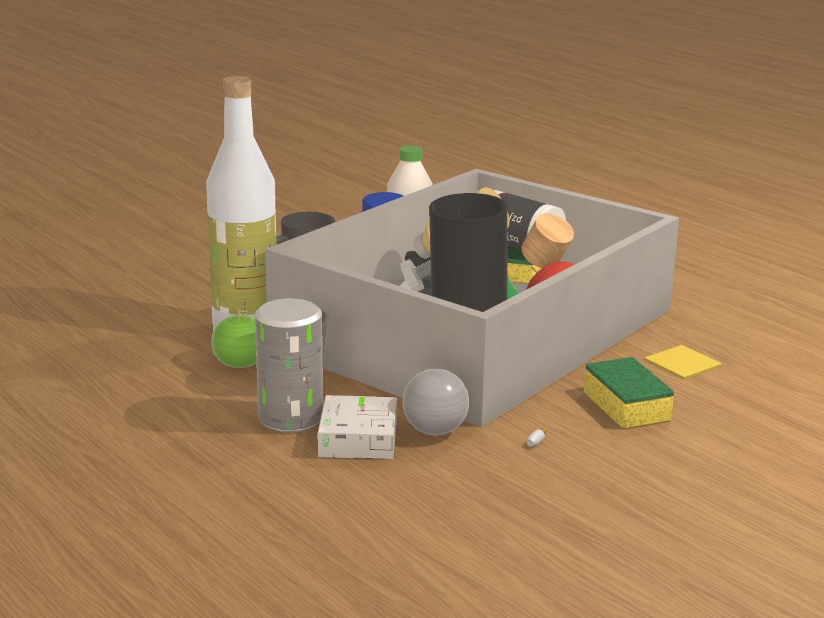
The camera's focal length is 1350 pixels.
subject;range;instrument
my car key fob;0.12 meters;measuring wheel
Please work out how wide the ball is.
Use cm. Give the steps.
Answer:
Distance ≈ 133.1 cm
Edges: (402, 402), (468, 402)
Size in the image = 468 - 402 = 66 px
True size = distance · size in the image / focal length = 133.1 · 66 / 1350 = 6.5 cm
